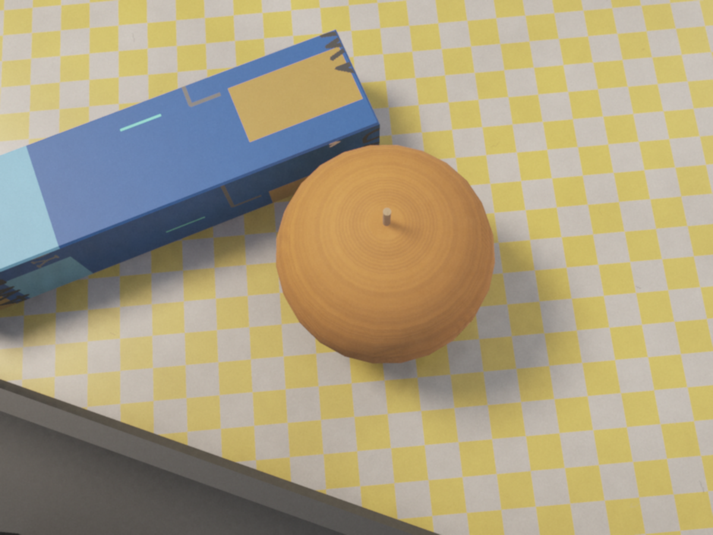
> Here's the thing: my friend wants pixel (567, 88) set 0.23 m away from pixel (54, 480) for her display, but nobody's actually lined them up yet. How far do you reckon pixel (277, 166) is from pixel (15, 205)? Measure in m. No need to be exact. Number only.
0.1
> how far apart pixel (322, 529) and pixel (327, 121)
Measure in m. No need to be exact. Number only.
0.15
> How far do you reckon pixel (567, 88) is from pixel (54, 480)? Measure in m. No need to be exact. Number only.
0.26
